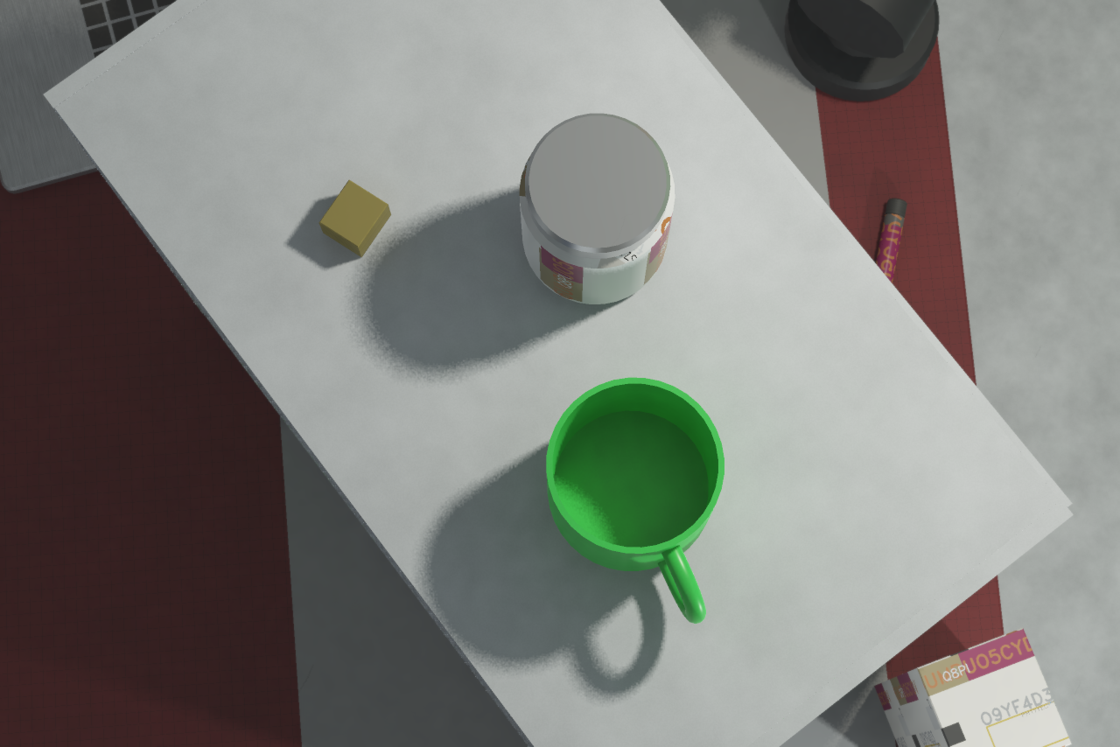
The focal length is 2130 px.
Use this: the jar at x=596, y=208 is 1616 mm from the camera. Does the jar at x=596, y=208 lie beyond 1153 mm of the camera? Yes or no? yes
